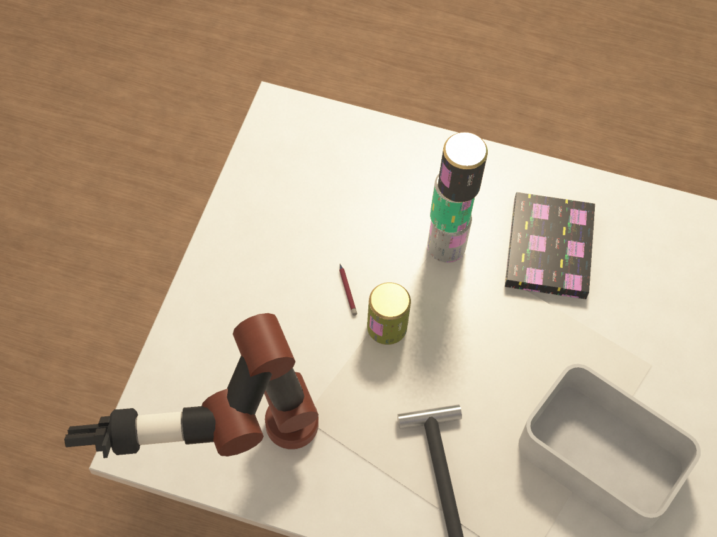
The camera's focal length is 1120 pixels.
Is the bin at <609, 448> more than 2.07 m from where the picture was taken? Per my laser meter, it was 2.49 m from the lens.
Yes.
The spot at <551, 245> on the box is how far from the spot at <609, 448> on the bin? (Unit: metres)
Taking depth into account, the spot at <609, 448> on the bin and the spot at <551, 245> on the box are 0.51 m apart.
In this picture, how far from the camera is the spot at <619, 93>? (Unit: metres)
The distance from the camera to the spot at <619, 93> is 4.5 m.
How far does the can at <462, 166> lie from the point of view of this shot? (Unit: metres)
The can at <462, 166> is at a depth of 2.35 m.
